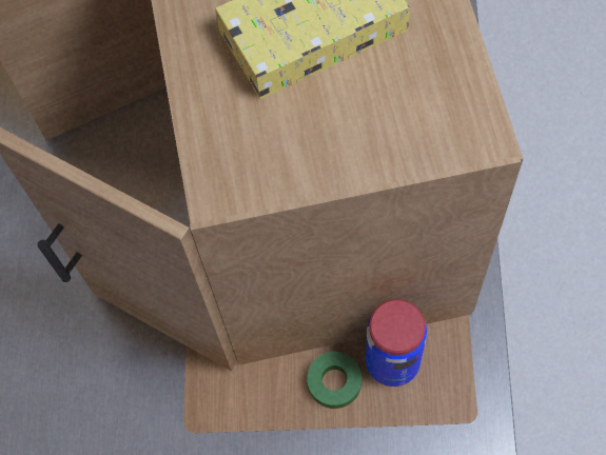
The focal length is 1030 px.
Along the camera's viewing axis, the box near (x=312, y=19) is 96 cm out.
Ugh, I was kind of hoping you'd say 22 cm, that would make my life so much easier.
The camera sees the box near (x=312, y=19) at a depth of 96 cm.
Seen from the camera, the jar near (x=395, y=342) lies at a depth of 117 cm.
